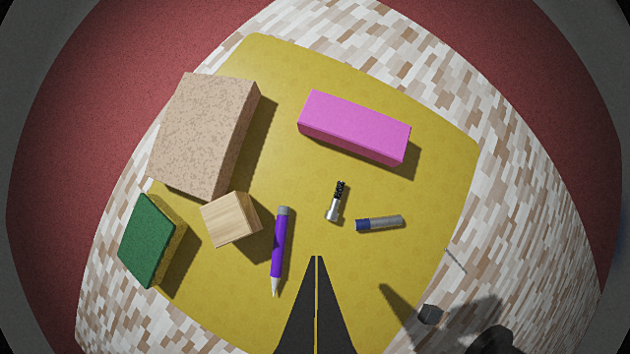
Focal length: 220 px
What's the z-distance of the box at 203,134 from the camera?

~17.6 cm

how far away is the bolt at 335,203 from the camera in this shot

~18.6 cm

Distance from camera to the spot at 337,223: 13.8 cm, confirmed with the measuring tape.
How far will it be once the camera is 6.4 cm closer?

7.4 cm

